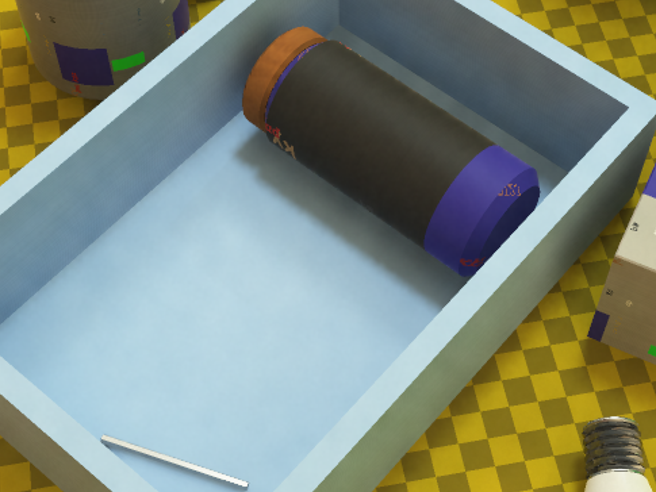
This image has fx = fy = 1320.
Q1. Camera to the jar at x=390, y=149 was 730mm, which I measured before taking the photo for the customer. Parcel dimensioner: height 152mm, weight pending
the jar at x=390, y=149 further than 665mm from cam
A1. Yes.

